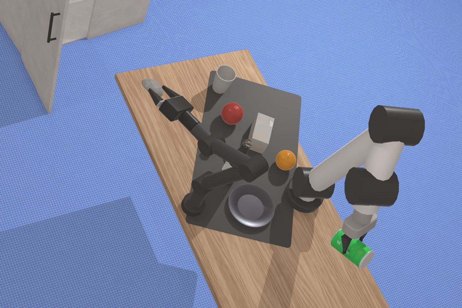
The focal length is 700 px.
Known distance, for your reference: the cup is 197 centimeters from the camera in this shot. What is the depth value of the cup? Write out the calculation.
Depth = 197.0 cm (given)
So the depth is 197.0 cm.
